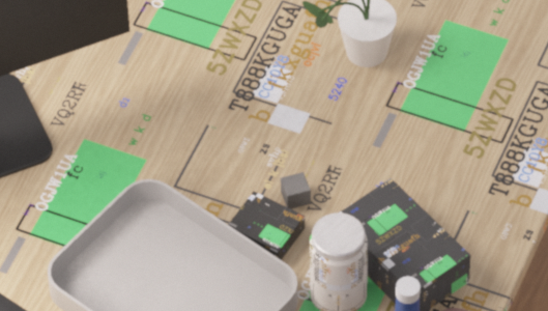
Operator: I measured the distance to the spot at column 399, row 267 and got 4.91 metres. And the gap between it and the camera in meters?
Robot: 4.91 metres
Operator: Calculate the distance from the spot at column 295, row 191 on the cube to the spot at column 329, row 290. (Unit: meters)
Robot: About 0.21 metres
